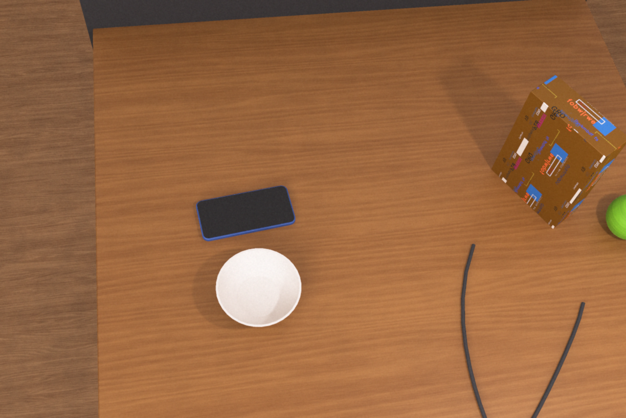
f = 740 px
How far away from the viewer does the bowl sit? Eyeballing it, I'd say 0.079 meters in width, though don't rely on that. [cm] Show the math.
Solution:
Physical size: about 13.1 cm
Endpoints: (216, 287), (301, 287)
Apparent size = 301 - 216 = 85 px
Distance = focal length * physical size / apparent size = 740 * 13.1 / 85 = 114.0 cm
